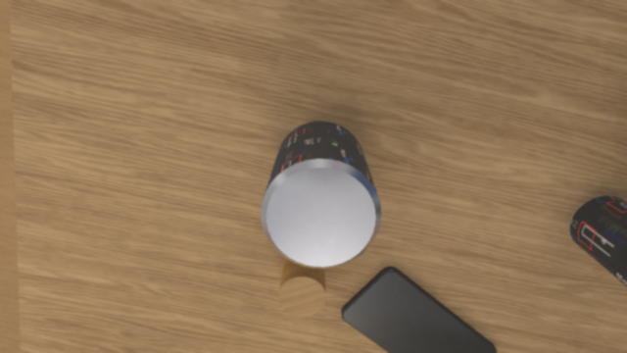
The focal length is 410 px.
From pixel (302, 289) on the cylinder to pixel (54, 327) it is 0.268 m.
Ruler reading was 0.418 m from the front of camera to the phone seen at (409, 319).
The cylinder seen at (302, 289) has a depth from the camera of 0.36 m.
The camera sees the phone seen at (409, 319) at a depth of 0.418 m.
